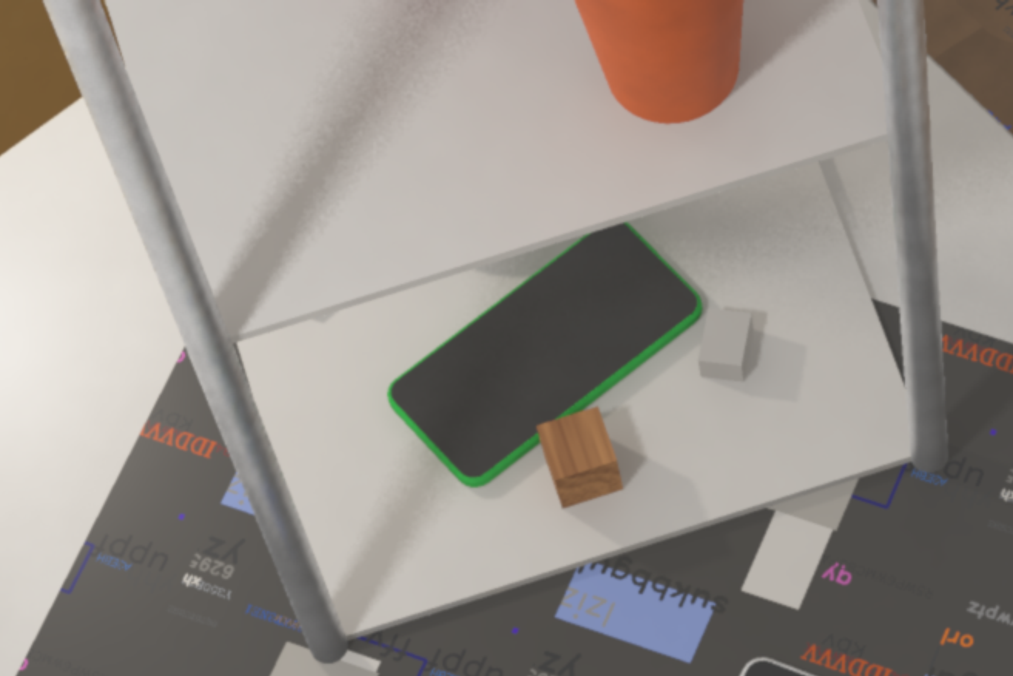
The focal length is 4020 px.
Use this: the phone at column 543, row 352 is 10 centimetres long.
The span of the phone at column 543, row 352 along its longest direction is 10 centimetres.
